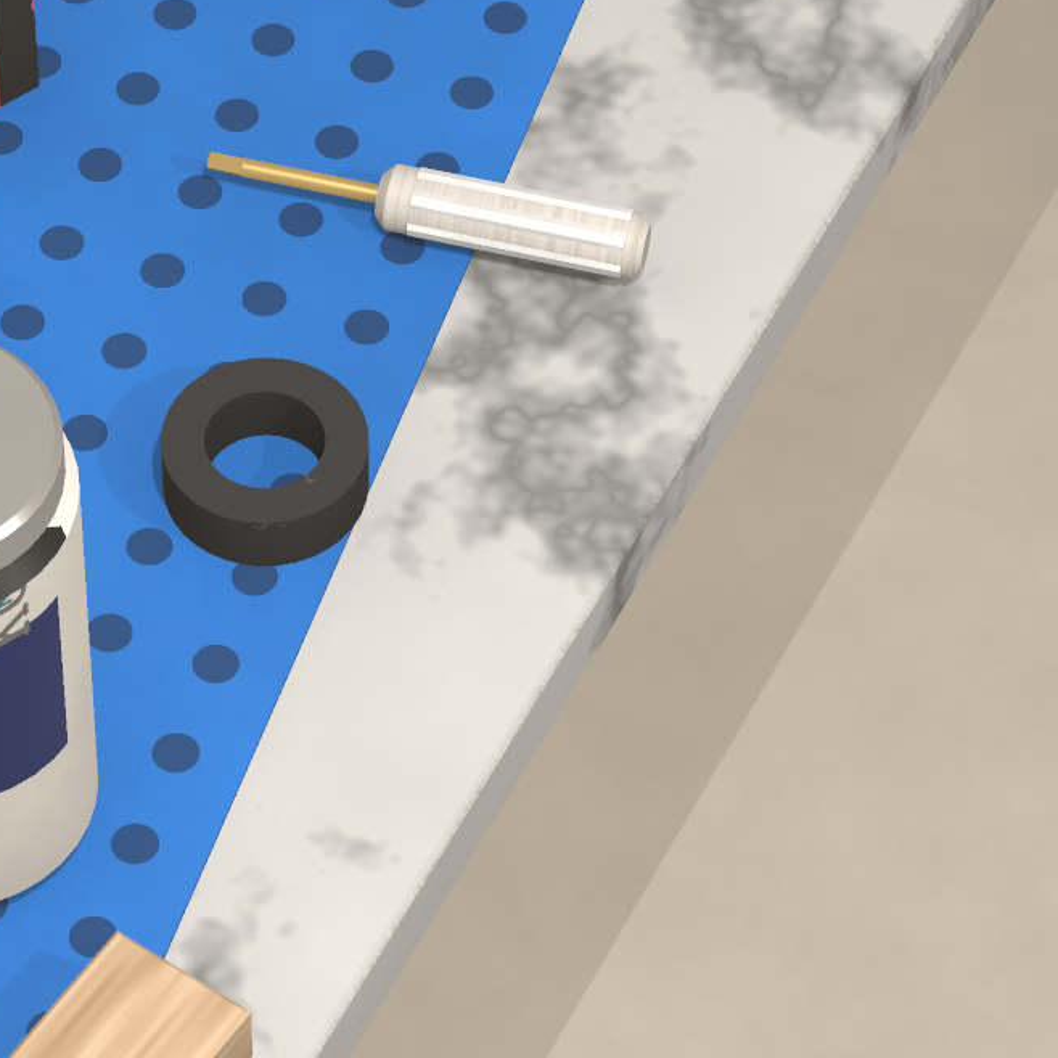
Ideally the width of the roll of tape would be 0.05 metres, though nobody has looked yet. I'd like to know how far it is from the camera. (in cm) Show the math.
True size: about 5.4 cm
Edge pixels: (163, 461), (369, 461)
Size in pixels = 369 - 163 = 206 px
Focal length: about 5730 px
Distance = focal length * true size / size in pixels = 5730 * 5.4 / 206 = 150.2 cm
